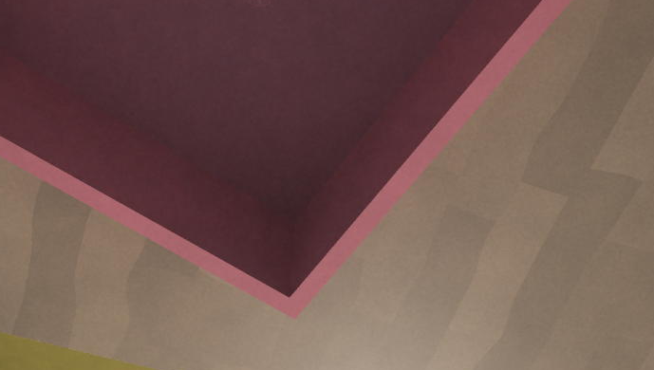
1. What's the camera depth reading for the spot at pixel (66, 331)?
Around 255 mm.
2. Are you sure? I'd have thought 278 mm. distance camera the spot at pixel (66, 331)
Around 255 mm.
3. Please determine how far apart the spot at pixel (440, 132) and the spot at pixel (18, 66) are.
Around 115 mm.
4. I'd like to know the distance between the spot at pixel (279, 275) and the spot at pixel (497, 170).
Around 73 mm.
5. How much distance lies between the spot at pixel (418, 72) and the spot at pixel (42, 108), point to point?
Around 100 mm.
